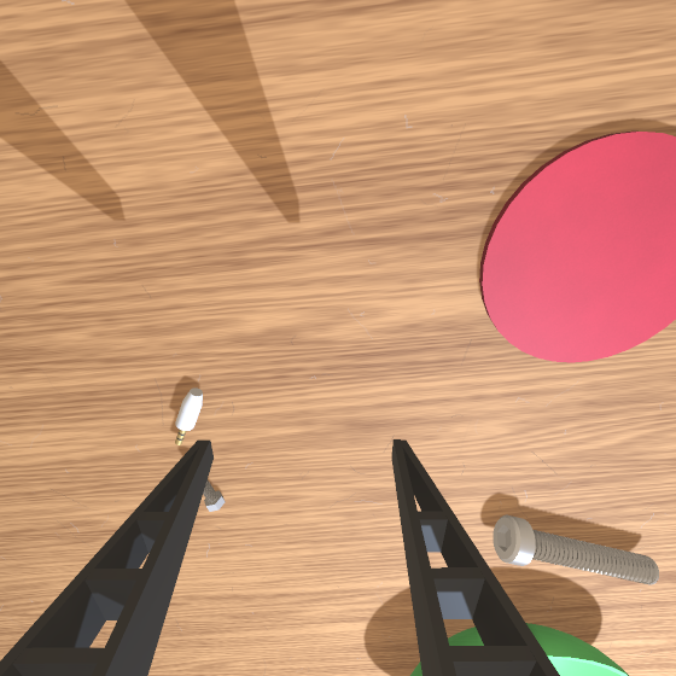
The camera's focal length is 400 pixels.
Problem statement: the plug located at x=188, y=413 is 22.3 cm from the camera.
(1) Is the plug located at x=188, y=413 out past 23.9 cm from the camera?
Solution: No
